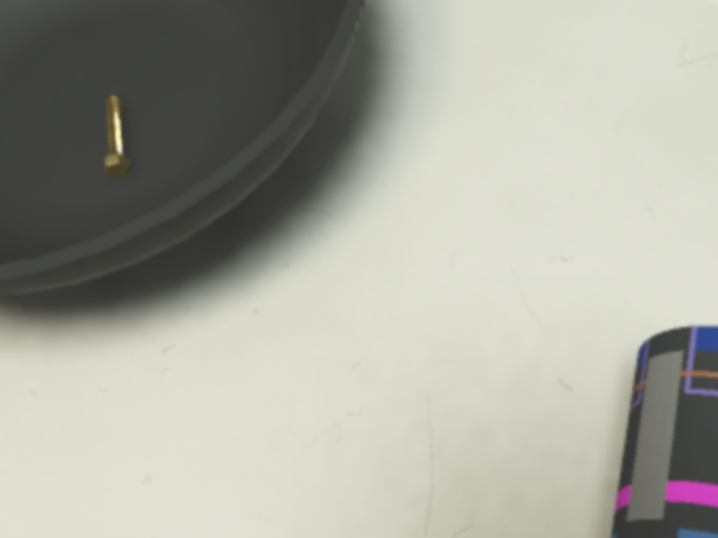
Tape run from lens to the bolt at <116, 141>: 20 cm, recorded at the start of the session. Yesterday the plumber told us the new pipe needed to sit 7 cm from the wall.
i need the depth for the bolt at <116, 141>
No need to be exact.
20 cm.
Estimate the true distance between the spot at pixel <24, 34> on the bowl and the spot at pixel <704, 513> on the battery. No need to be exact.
I get 19 cm.
